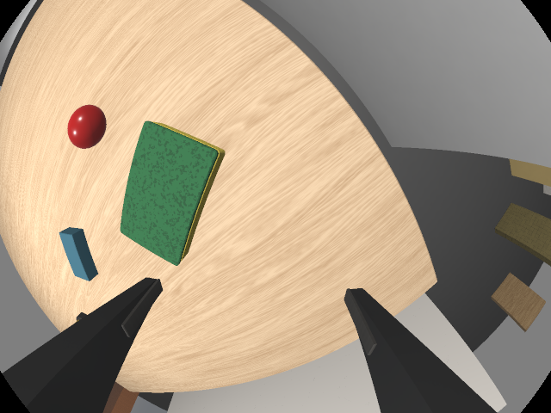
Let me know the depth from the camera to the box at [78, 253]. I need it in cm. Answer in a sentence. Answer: The camera is 17.4 centimetres from the box at [78, 253].
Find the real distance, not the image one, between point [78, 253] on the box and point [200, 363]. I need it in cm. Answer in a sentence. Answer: I get 26.8 centimetres.
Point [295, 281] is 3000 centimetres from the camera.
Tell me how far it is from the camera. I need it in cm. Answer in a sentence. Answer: 3000 centimetres can't be right. It looks like about 20 centimetres.
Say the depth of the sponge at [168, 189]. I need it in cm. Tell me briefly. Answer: 14.5 centimetres or so.
